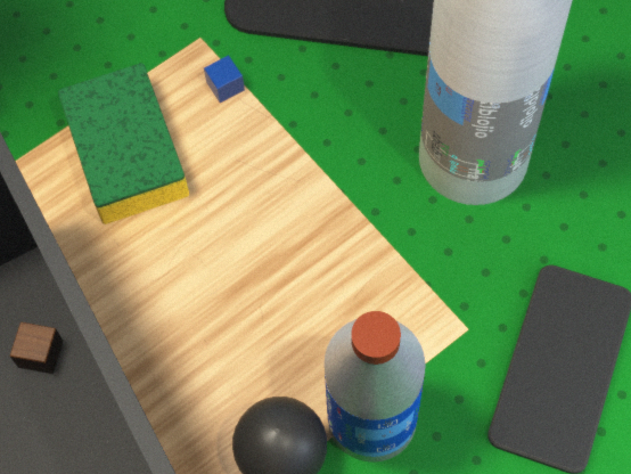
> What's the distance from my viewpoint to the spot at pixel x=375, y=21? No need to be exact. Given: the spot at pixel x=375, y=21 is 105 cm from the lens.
105 cm
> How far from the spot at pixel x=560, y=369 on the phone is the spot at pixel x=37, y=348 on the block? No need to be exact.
39 cm
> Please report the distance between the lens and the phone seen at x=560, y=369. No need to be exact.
92 cm
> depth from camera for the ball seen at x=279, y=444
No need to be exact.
84 cm
